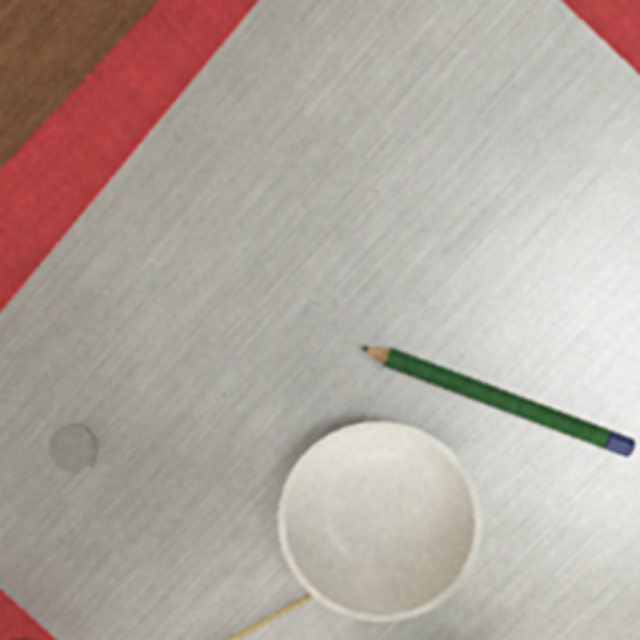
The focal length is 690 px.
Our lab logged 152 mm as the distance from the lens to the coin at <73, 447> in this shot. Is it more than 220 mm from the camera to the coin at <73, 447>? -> No.
